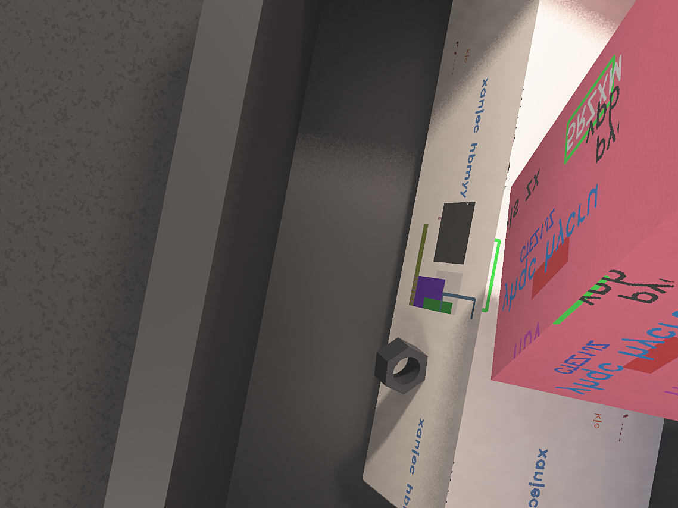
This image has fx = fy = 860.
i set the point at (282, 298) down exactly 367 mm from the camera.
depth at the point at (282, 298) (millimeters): 367
